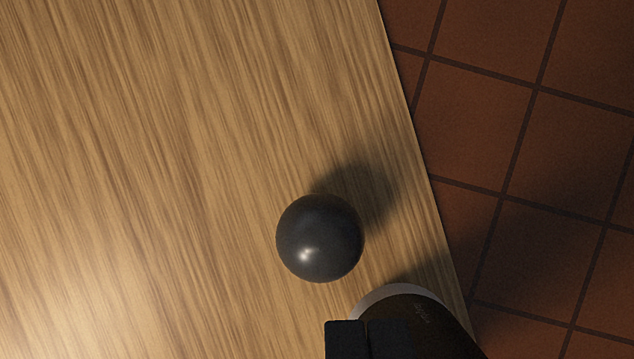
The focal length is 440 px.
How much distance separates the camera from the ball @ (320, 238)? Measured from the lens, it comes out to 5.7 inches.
5.7 inches
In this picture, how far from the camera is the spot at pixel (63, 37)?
Roughly 6.6 inches
